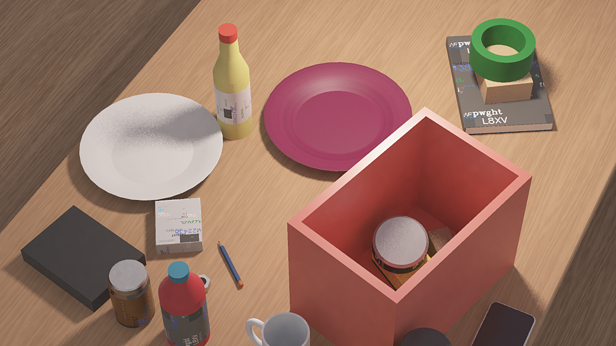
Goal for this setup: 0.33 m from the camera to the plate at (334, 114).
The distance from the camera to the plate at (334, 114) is 2.12 m.
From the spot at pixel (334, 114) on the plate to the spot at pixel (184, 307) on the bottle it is 0.54 m.
